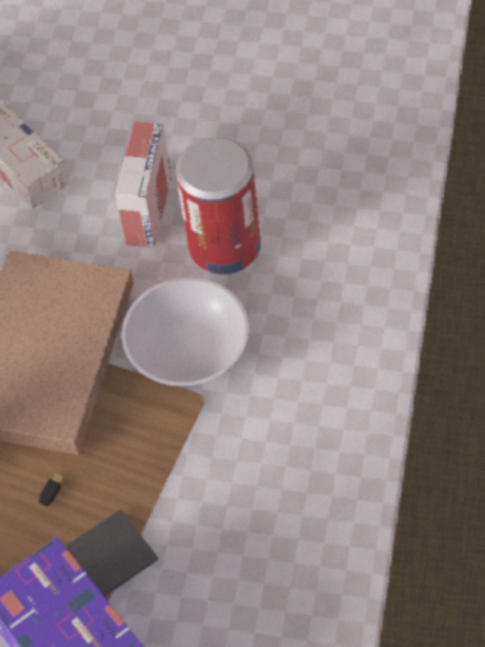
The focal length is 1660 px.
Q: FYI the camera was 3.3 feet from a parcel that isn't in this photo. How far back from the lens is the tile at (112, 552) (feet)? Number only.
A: 4.4
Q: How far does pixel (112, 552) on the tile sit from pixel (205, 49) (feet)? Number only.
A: 1.8
